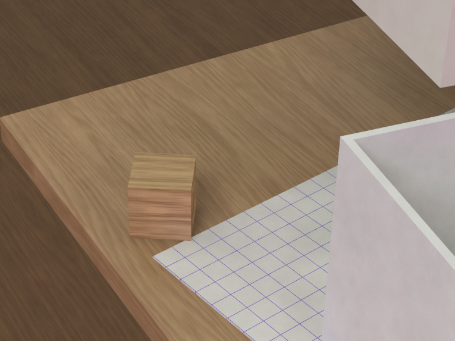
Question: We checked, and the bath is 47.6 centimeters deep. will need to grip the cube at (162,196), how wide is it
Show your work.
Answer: Depth ≈ 87.0 cm
Opposite edges: (128, 194), (196, 198)
Span in pixels = sqrt((196 - 128)^2 + (198 - 194)^2) = 68 px
Focal length ≈ 1130 px
Physical span = depth * span in pixels / focal length = 87.0 * 68 / 1130 = 5.2 cm
